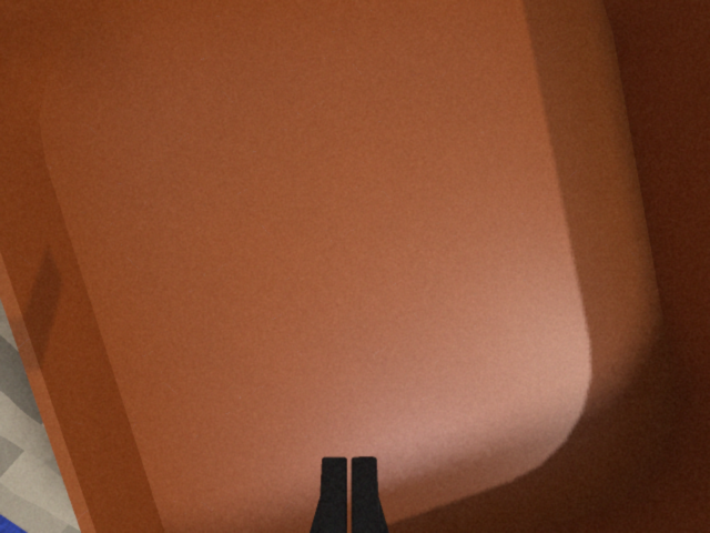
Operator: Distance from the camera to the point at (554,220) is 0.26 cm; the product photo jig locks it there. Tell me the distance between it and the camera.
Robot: 0.26 cm can't be right. It looks like about 29 cm.
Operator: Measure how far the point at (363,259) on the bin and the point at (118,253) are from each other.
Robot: 10.7 cm
